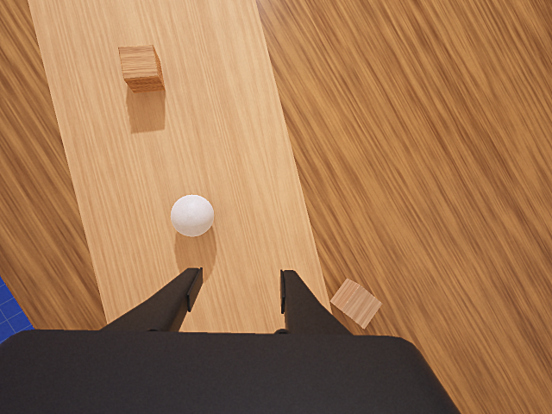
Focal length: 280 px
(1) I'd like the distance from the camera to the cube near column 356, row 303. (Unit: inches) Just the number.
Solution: 11.1
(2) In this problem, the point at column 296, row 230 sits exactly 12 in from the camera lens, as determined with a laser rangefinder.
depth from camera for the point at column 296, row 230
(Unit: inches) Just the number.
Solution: 12
